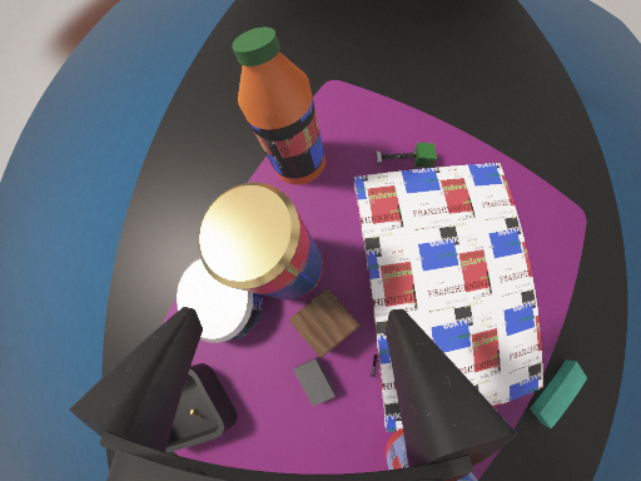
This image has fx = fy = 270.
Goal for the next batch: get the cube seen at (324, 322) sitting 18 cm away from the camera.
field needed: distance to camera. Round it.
21 cm.

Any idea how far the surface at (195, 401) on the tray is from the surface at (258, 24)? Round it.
61 cm.

